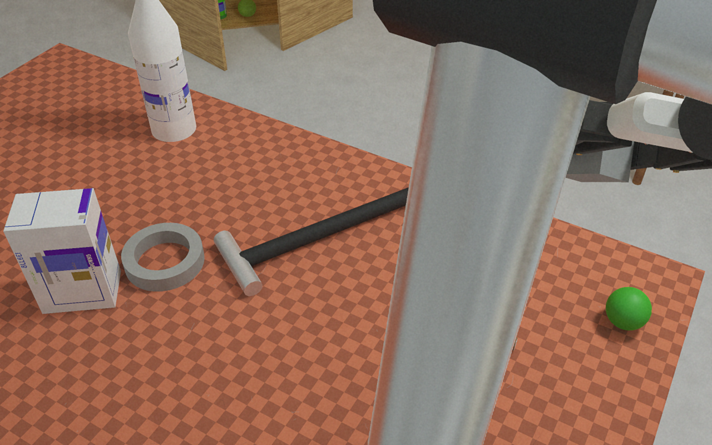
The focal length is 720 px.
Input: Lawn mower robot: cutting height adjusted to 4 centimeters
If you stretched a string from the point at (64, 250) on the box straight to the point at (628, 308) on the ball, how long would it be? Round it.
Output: 70 centimeters
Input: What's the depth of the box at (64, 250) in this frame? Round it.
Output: 88 centimeters
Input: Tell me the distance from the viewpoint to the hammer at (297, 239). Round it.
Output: 102 centimeters
